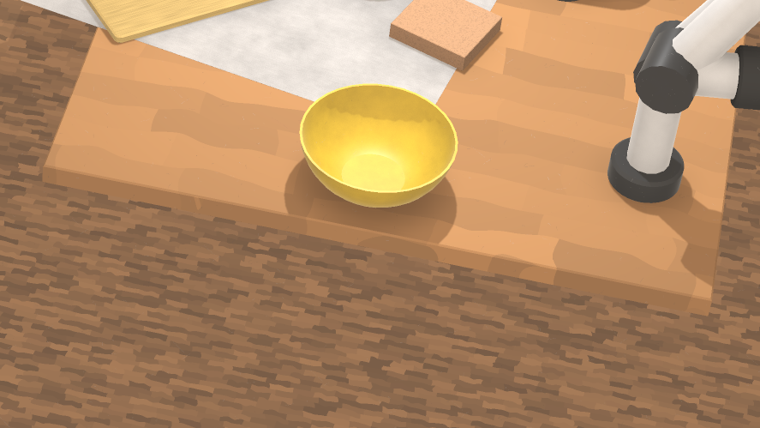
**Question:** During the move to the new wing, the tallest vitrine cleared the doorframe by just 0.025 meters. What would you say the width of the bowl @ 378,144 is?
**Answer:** The bowl @ 378,144: about 0.19 meters.

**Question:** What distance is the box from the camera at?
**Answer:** The camera is 3.64 meters from the box.

